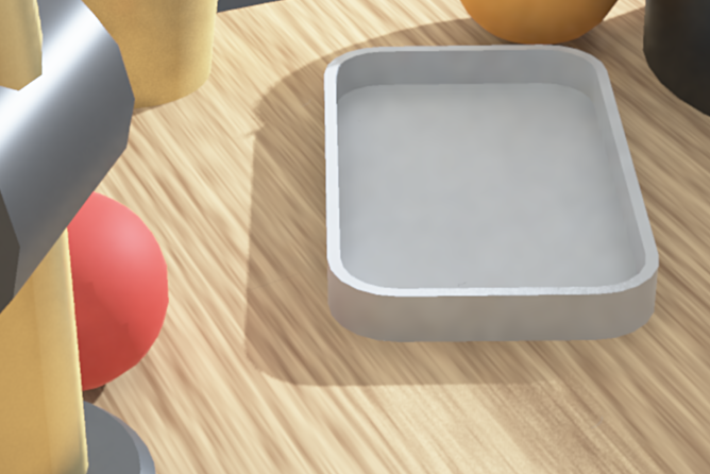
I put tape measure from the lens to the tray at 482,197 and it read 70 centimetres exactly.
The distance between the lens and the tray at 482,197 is 70 centimetres.
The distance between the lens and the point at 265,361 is 62 centimetres.
